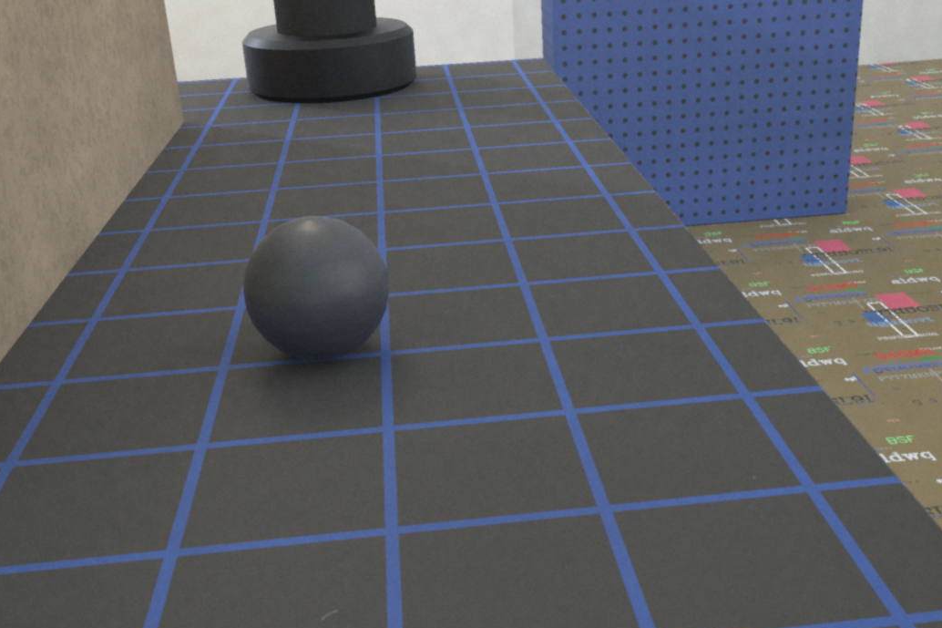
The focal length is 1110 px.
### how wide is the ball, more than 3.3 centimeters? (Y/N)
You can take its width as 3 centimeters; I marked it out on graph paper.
N

